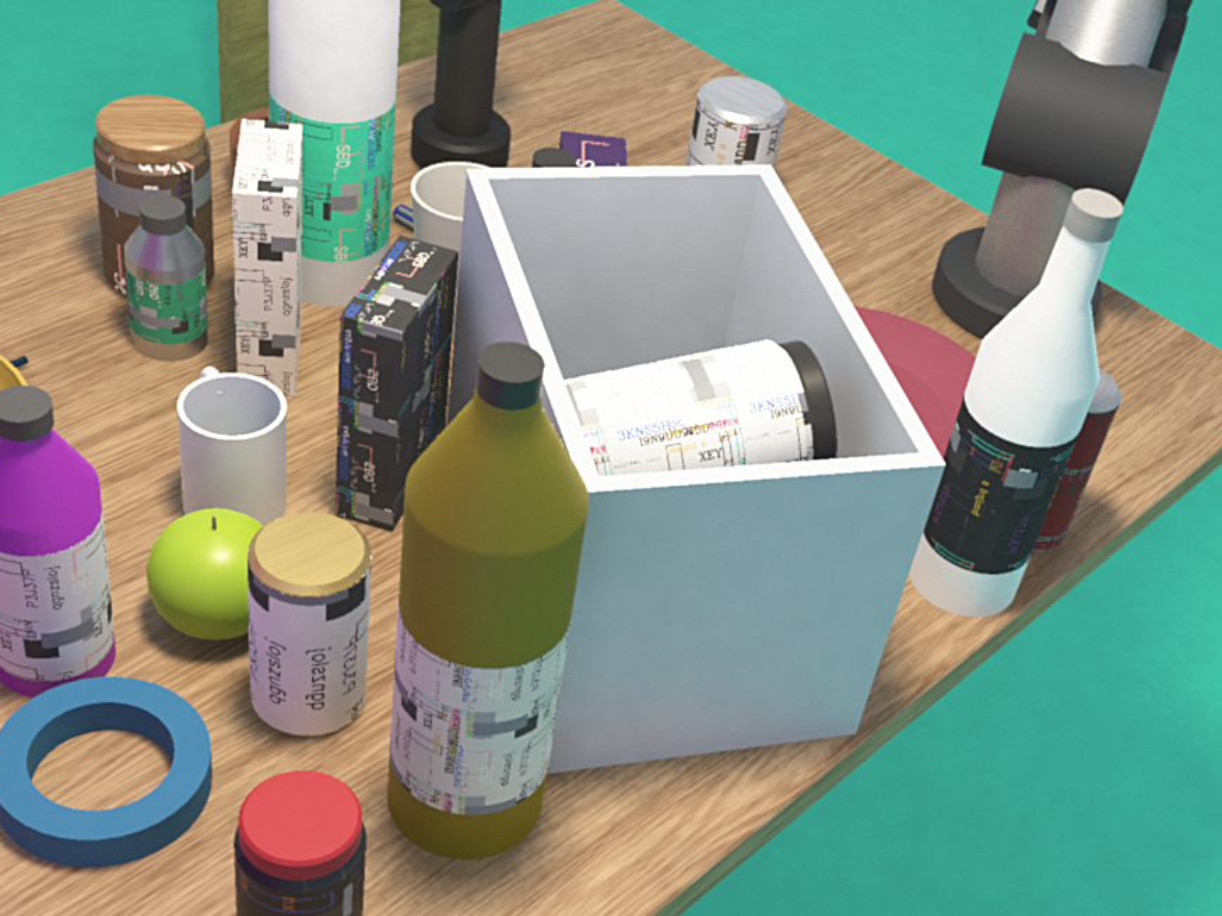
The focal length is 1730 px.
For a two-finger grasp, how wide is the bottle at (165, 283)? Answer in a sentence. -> The true width of the bottle at (165, 283) is 5.2 cm.
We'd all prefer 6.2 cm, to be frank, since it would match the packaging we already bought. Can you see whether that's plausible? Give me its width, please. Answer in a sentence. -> The physical width of the bottle at (165, 283) comes out to 5.2 cm.
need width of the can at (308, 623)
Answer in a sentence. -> The span of the can at (308, 623) from edge to edge is 6.4 cm.
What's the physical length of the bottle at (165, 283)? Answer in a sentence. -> Along its longest axis, the bottle at (165, 283) measures 11.8 cm.
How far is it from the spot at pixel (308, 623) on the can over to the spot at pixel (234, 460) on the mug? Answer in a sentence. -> The segment joining the spot at pixel (308, 623) on the can and the spot at pixel (234, 460) on the mug has a length of 17.9 cm.
